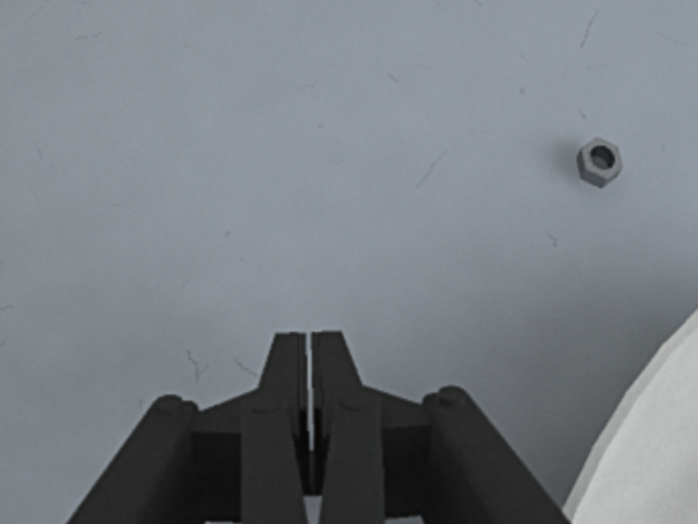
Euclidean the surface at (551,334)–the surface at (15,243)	19 cm
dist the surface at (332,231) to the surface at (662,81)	13.1 cm
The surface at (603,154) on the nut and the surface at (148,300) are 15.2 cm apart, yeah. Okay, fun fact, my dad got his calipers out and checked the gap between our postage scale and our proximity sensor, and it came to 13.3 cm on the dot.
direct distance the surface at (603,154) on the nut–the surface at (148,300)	15.2 cm
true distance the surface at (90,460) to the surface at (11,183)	12.1 cm
